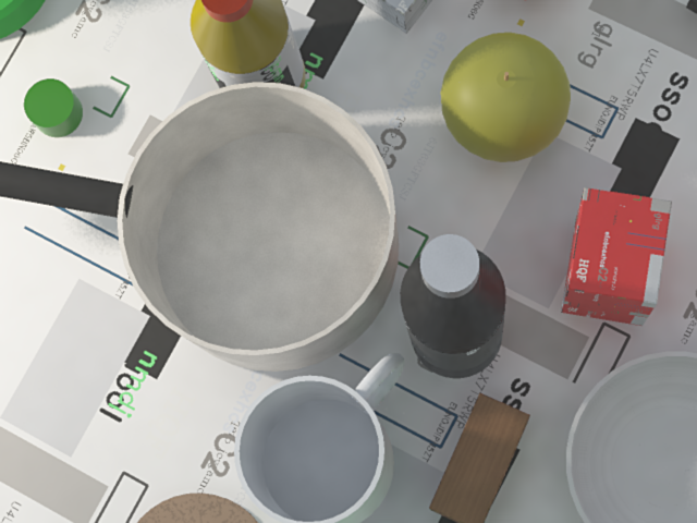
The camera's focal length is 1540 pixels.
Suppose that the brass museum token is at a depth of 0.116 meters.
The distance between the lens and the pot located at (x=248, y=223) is 1.027 meters.
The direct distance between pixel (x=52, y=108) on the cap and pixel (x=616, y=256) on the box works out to 0.389 meters.
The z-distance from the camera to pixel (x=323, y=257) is 1.018 meters.
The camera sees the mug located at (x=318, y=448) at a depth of 0.993 meters.
